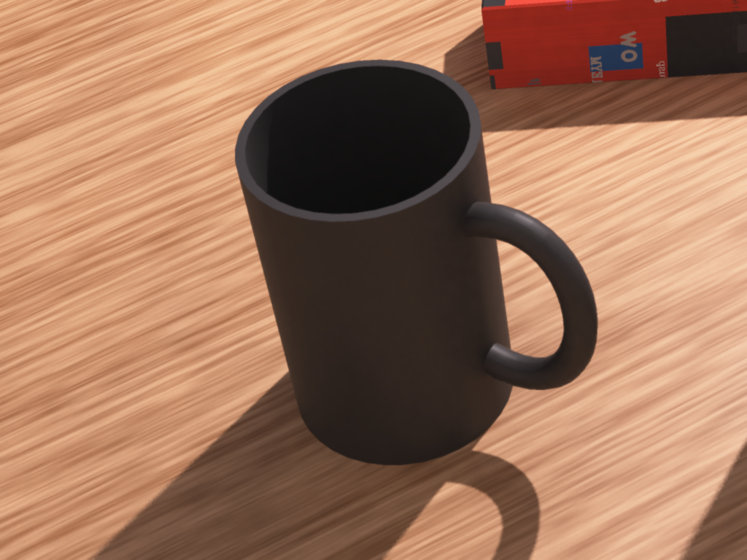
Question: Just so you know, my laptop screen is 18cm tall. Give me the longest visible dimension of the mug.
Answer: Roughly 12.2cm.

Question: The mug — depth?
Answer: Roughly 51.3cm.

